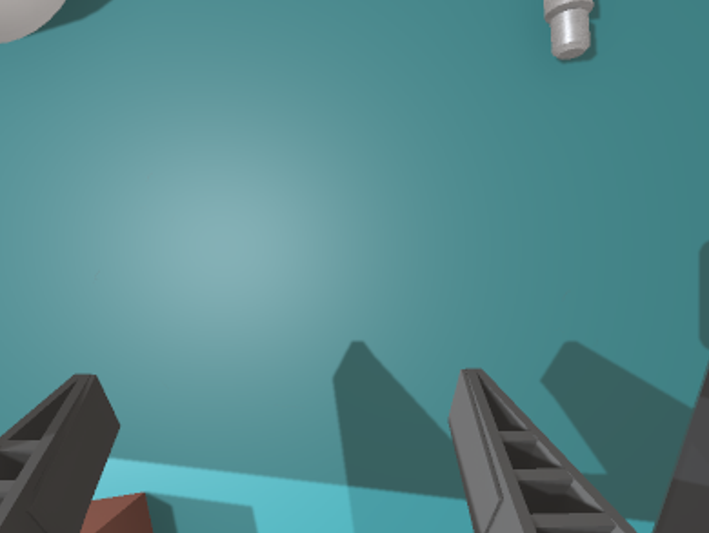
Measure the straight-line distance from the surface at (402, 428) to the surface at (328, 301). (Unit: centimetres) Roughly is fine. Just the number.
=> 6
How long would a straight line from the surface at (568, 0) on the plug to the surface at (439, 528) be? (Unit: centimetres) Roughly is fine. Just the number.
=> 19
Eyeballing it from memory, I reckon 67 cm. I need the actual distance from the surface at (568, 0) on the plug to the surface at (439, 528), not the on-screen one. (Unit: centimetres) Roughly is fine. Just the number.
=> 19
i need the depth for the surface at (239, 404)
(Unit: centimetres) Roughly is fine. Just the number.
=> 19
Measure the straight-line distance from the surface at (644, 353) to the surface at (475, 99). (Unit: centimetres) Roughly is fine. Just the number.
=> 11
